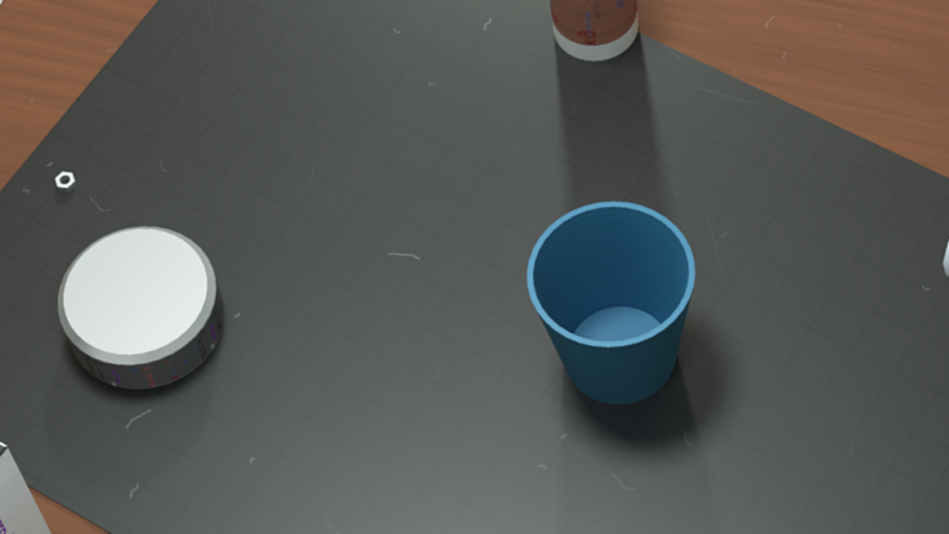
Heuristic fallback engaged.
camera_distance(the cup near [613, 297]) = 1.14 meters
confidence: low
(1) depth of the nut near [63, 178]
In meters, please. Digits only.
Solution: 1.64
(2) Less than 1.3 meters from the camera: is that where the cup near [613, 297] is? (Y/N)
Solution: N
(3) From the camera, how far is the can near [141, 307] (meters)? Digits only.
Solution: 1.55
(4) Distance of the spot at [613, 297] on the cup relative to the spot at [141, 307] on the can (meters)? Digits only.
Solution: 0.25
